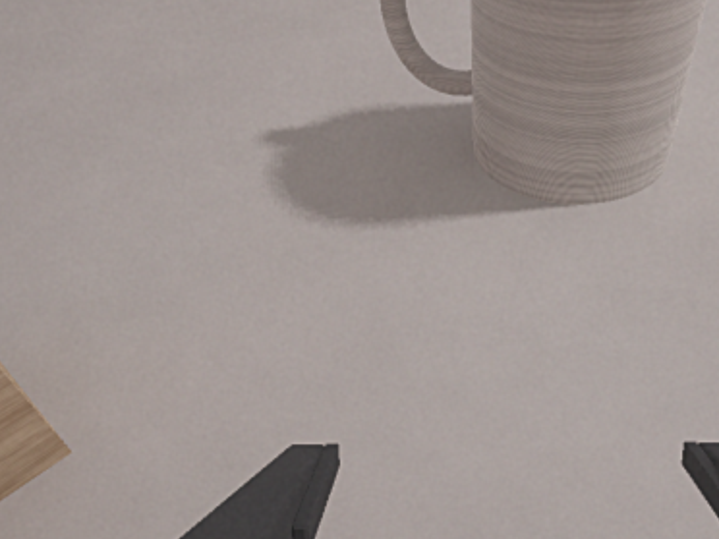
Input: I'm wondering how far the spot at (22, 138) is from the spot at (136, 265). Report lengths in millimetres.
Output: 118mm
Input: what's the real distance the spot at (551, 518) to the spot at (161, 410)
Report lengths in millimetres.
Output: 112mm
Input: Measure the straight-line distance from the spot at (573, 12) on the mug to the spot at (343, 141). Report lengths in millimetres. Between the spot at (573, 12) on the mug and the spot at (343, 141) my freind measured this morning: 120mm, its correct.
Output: 120mm
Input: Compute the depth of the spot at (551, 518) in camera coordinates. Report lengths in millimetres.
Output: 149mm
